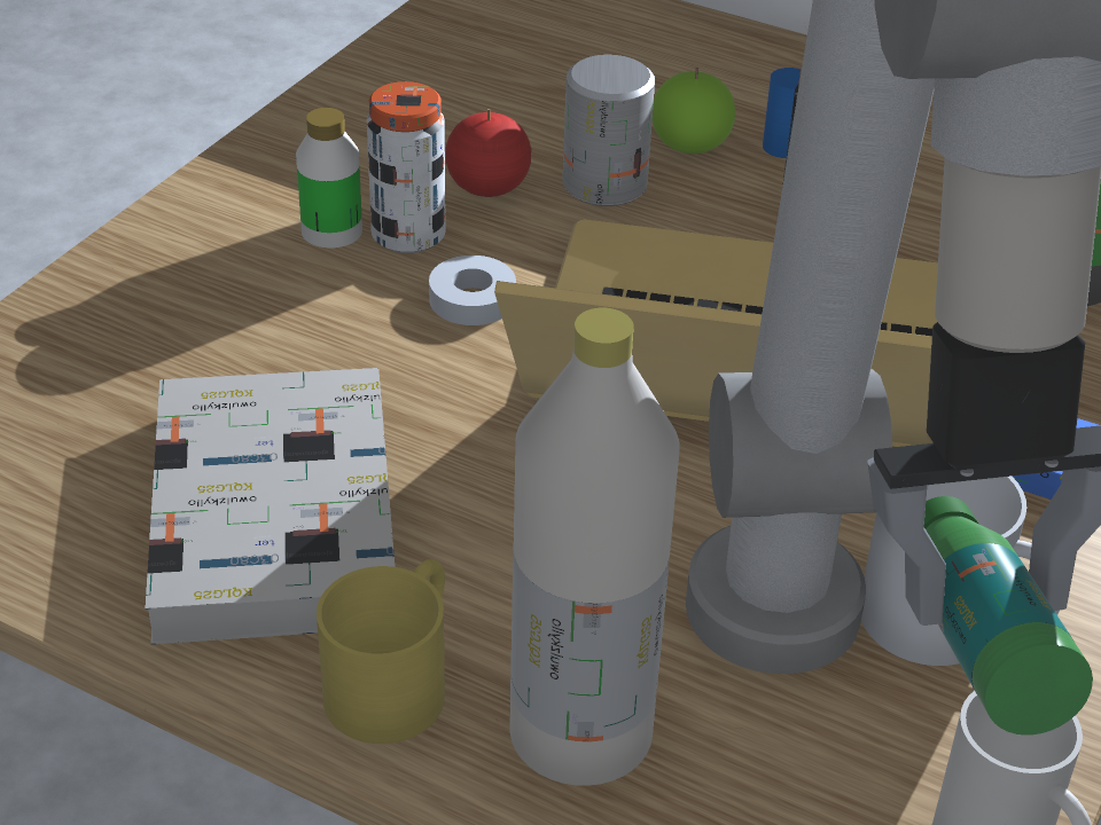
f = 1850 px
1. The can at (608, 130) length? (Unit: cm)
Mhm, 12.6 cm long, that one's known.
12.6 cm
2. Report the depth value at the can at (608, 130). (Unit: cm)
about 153.4 cm
